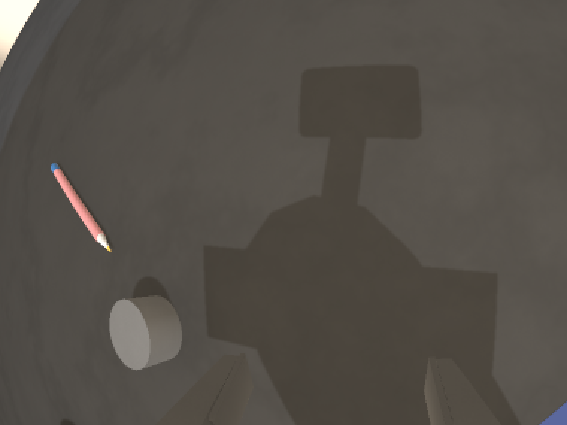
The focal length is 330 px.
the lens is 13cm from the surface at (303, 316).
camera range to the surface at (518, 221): 9.7cm.
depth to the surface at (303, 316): 13cm.
